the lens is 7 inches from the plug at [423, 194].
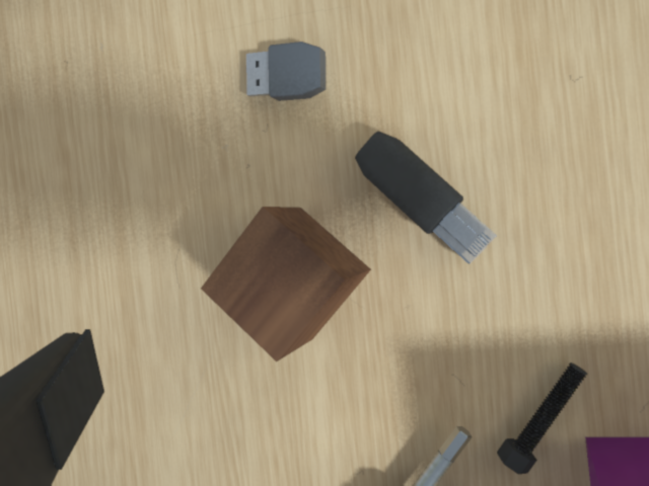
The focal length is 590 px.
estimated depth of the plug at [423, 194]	7 inches
